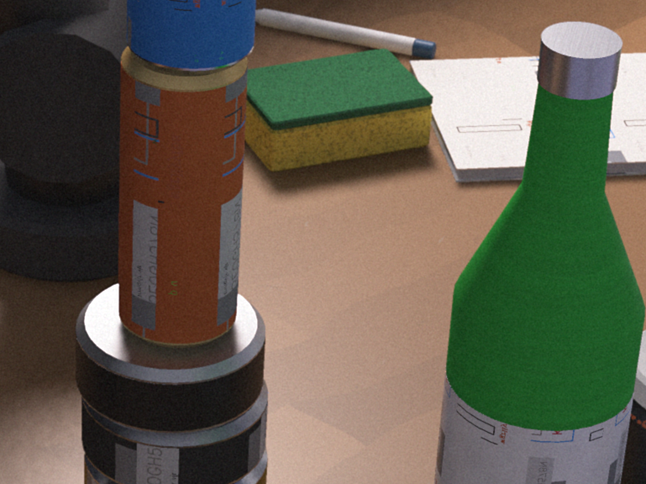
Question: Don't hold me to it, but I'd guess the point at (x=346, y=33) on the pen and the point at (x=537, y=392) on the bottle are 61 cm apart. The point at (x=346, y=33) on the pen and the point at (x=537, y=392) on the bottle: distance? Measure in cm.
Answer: 64.6 cm

